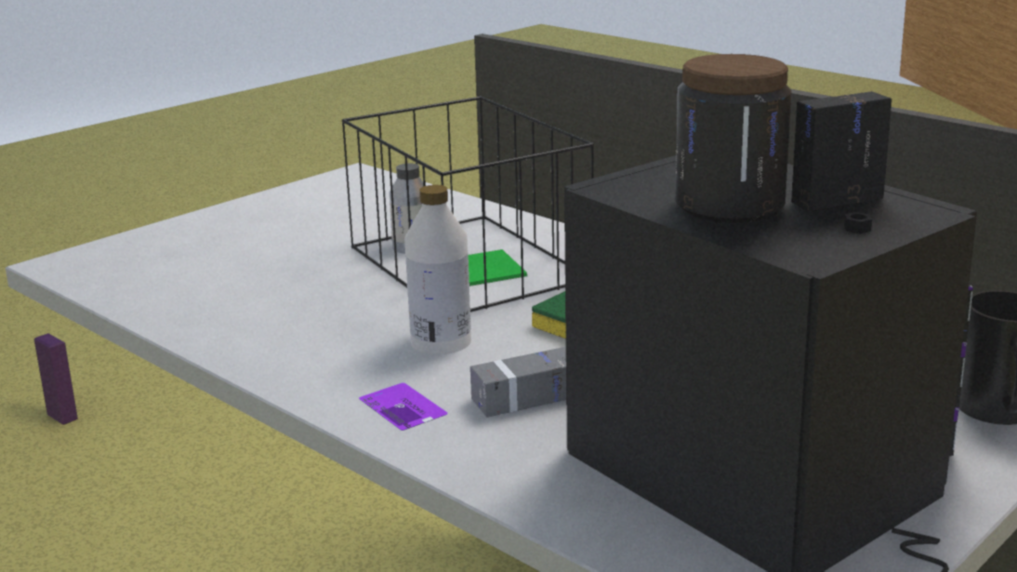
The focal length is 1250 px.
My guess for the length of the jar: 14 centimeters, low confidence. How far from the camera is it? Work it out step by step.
Real span ≈ 13.4 cm
Edge pixels: (727, 221), (736, 54)
Apparent span = sqrt((736 - 727)^2 + (221 - 54)^2) = 167 px
Distance from the camera = focal length * real span / apparent span = 1250 * 13.4 / 167 = 100.3 cm
